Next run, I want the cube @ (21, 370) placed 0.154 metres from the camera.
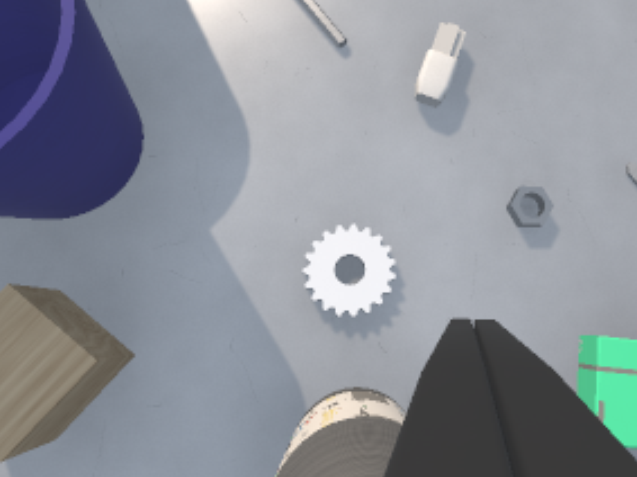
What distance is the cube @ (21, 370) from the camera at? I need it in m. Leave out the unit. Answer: 0.215
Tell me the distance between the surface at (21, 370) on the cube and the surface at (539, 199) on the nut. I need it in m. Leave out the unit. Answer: 0.191
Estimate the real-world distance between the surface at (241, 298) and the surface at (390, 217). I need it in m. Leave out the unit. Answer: 0.066
